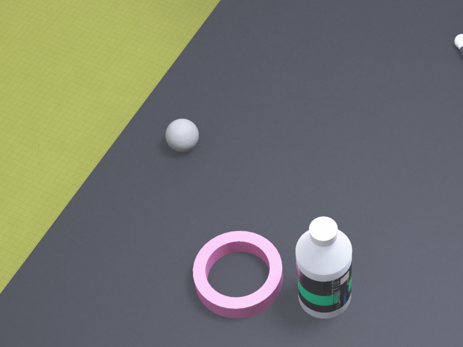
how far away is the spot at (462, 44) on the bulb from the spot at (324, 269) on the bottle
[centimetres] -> 45.7cm
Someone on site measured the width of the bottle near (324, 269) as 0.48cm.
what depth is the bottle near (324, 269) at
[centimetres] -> 113.8cm
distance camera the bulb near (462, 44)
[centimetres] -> 144.3cm
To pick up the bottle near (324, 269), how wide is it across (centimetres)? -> About 6.1cm, going by the photo. Is 0.48cm a typo?
